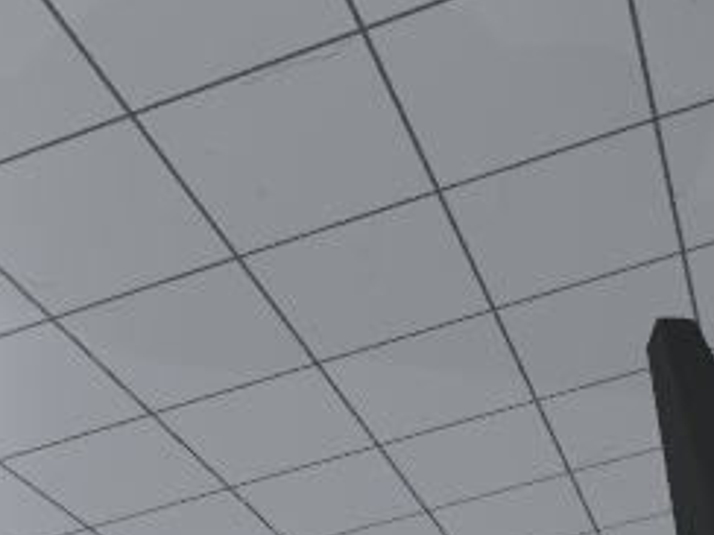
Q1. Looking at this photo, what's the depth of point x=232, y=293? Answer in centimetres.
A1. approx. 17.3 centimeters

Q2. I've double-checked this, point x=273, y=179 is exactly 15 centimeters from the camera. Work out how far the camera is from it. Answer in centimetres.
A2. 15 centimeters

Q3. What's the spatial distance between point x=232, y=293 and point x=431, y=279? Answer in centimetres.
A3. approx. 3.1 centimeters

